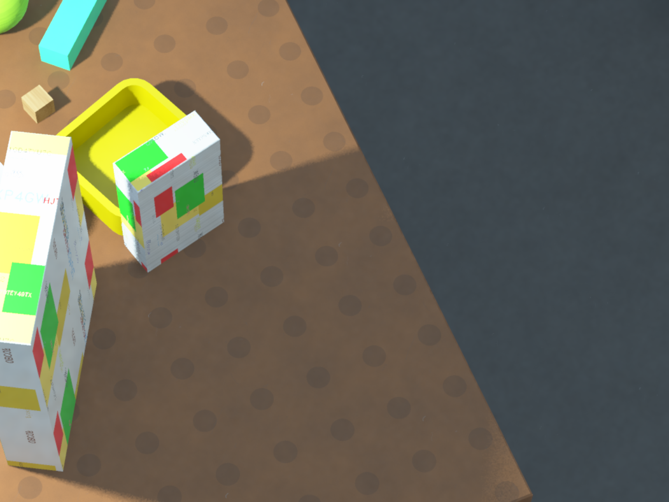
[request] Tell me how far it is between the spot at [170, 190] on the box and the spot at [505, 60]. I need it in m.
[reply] 1.27
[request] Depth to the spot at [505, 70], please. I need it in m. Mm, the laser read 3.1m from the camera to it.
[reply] 3.1
